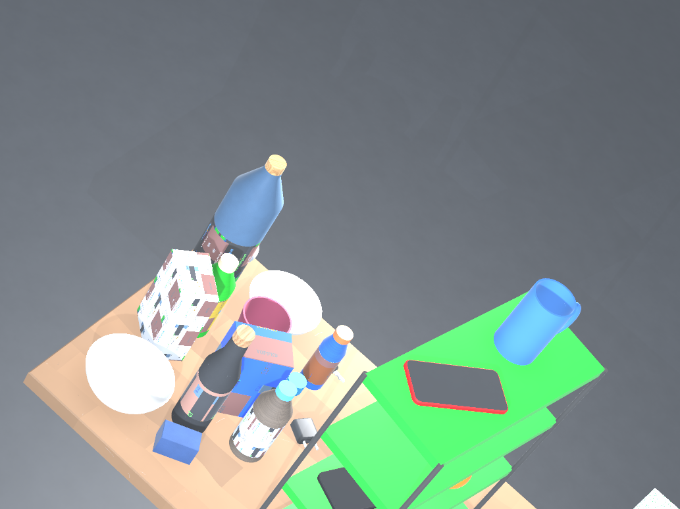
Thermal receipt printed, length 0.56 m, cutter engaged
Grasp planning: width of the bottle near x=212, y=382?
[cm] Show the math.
Distance from the camera: about 261.0 cm
Edge pixels: (200, 367), (233, 388)
Size in pixels = sqrt((233 - 200)^2 + (388 - 367)^2) = 39 px
Focal length: about 1740 px
Real size = distance from the camera * size in pixels / focal length = 261.0 * 39 / 1740 = 5.8 cm
